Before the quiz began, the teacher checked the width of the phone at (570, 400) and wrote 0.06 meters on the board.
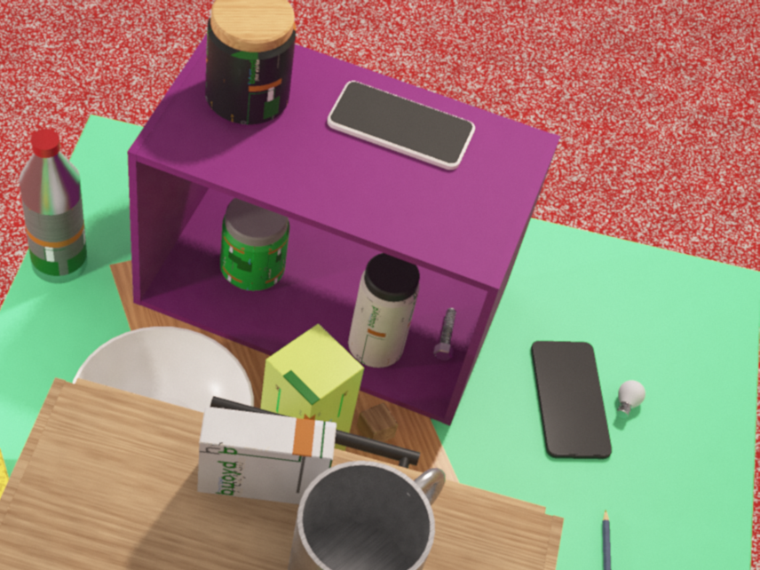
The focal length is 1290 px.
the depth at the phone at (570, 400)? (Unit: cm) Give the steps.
Physical size = 6.0 cm (as stated)
Edge pixels: (539, 404), (601, 395)
Apparent size = √((601 - 539)² + (404 - 395)²) = 63 px
Depth = focal length × physical size / apparent size = 1290 × 6.0 / 63 = 122.9 cm
